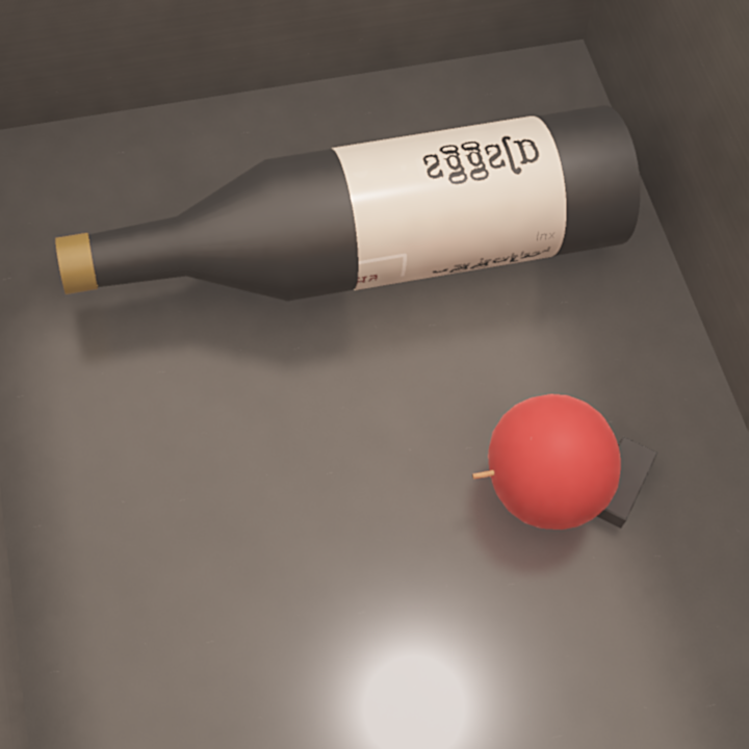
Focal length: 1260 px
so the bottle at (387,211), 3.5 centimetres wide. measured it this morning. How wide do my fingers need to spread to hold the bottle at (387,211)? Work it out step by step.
Actual size ≈ 3.5 cm, as given
There's nothing to calculate: the width is 3.5 cm.
